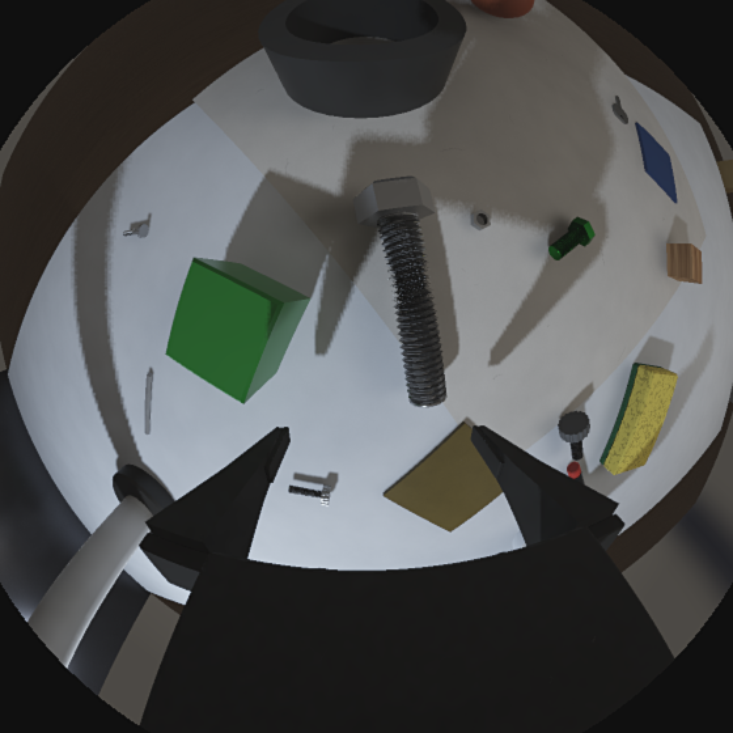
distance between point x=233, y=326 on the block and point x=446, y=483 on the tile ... 15.7 cm
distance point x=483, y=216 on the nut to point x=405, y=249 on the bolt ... 5.5 cm
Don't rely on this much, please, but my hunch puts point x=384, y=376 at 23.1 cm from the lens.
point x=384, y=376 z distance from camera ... 14.4 cm
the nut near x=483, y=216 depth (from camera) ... 11.5 cm
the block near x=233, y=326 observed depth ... 9.1 cm
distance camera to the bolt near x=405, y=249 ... 10.4 cm
